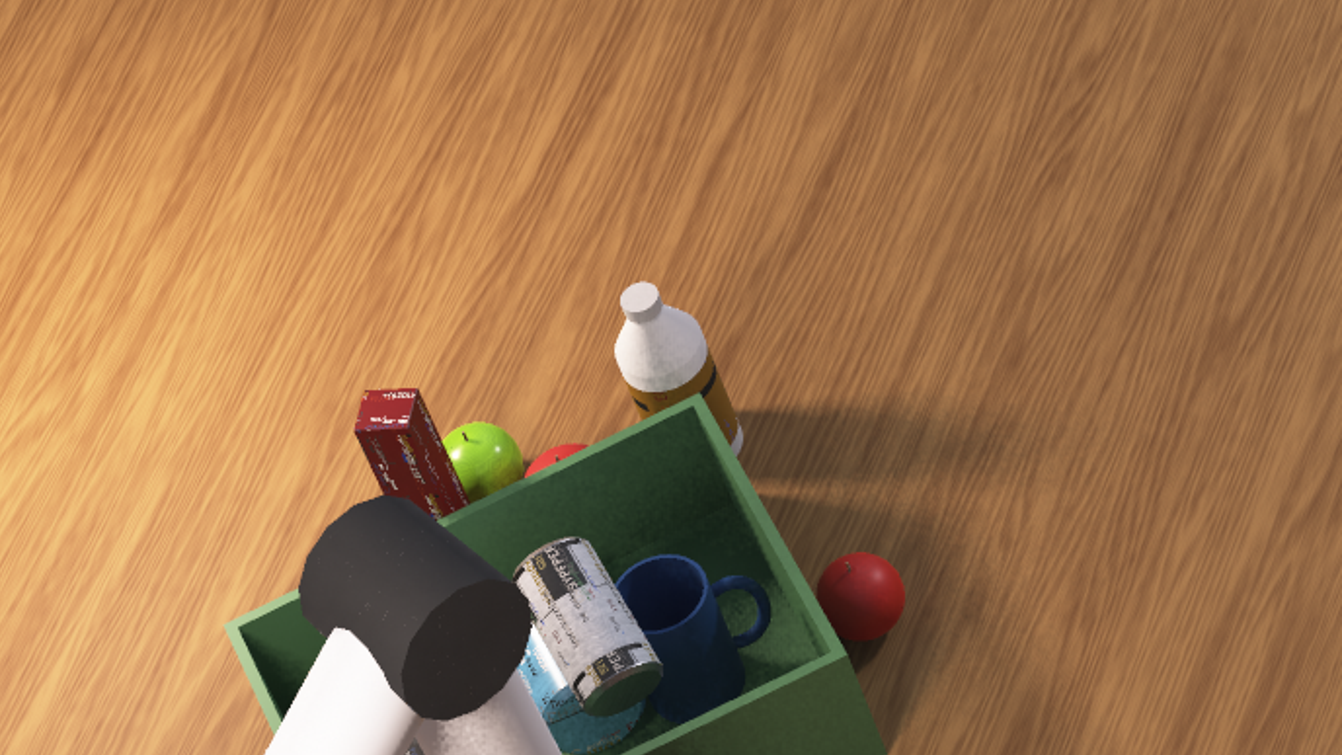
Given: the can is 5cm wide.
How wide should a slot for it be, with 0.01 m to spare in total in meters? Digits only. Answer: 0.06
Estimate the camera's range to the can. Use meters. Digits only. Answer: 3.67
